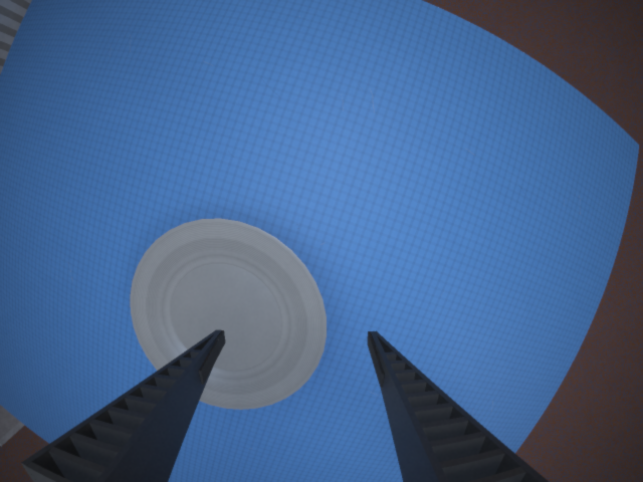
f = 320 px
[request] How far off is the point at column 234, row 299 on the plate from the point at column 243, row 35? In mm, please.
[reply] 267 mm
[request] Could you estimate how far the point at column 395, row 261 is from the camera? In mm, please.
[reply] 304 mm
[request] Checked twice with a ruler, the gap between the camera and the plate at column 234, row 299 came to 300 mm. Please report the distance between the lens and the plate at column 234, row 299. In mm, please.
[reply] 300 mm
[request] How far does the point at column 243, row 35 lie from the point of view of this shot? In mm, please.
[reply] 265 mm
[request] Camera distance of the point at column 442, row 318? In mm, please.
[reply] 309 mm
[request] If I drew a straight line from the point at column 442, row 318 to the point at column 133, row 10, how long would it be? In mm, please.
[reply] 489 mm
